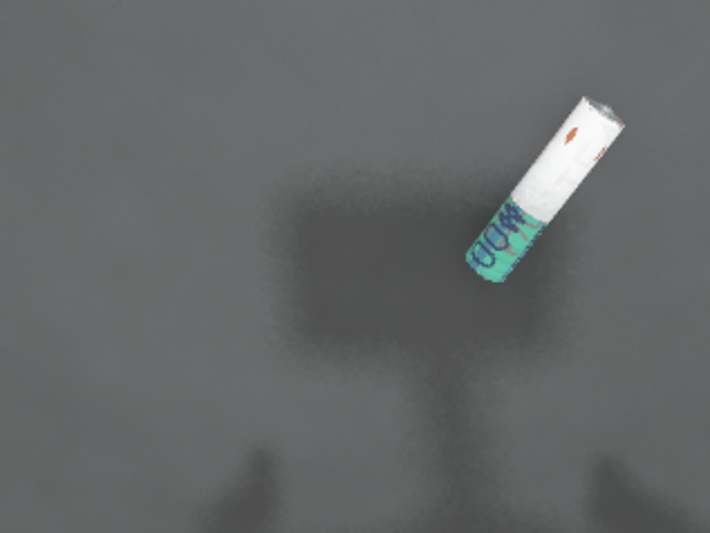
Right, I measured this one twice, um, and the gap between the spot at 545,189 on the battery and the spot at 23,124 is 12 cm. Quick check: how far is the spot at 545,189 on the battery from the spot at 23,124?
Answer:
12 cm
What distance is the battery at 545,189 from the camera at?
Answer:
19.7 cm
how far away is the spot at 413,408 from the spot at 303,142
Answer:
7.7 cm
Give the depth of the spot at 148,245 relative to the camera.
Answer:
22.3 cm
